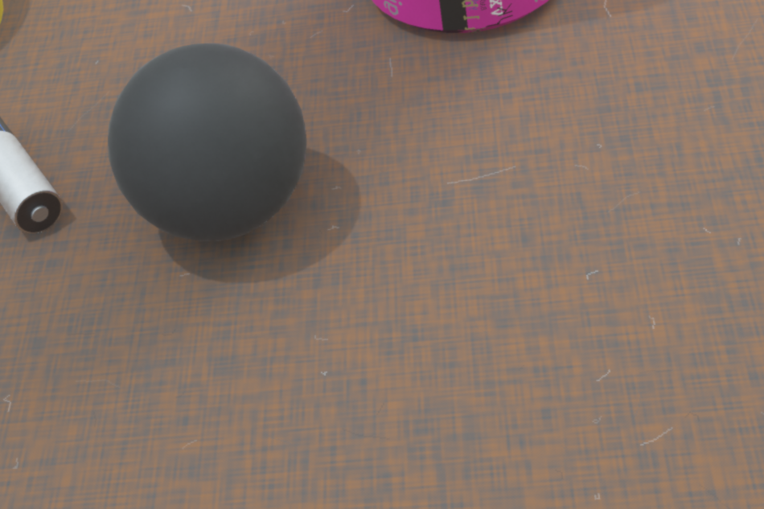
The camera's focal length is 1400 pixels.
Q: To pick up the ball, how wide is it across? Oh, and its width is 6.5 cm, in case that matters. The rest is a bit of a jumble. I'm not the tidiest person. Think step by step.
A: True span = 6.5 cm, as given
So the width is 6.5 cm.
